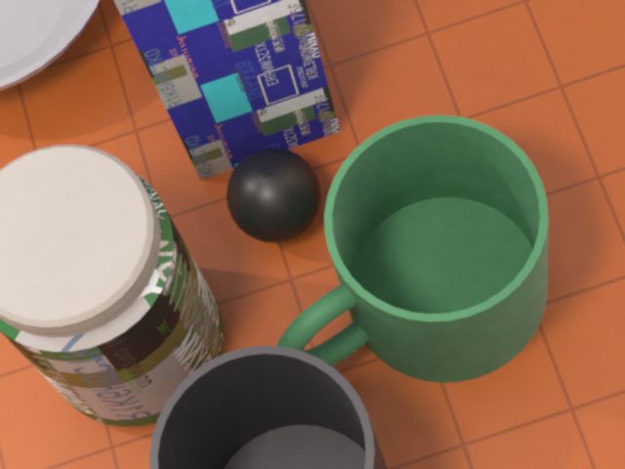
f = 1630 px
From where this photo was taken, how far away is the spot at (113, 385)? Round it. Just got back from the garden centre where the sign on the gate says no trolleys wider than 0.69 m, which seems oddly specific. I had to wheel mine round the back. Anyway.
About 0.61 m.
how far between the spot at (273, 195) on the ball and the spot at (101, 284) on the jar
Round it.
I'd say 0.12 m.
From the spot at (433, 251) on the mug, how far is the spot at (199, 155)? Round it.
About 0.11 m apart.
